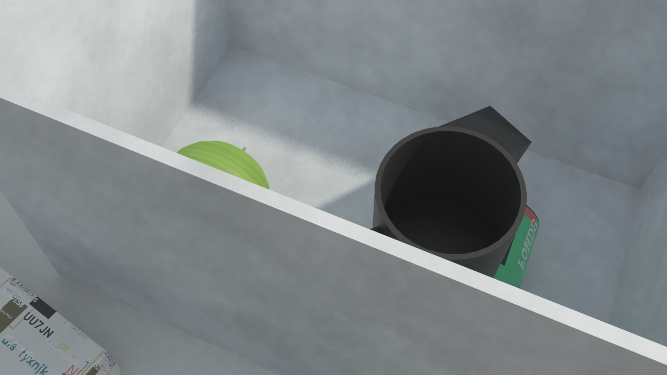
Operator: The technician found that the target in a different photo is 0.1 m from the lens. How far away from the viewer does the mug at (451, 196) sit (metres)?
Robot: Approx. 0.443 m
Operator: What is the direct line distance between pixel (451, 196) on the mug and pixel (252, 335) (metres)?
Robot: Approx. 0.152 m
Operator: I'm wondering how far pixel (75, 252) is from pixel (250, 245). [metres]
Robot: Approx. 0.177 m
